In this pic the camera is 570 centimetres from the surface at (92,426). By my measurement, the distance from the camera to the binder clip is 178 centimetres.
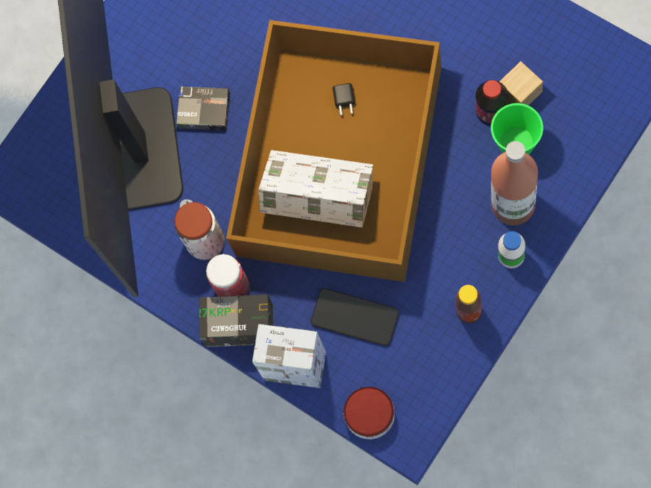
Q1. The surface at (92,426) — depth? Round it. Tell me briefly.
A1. It's 570 centimetres away.

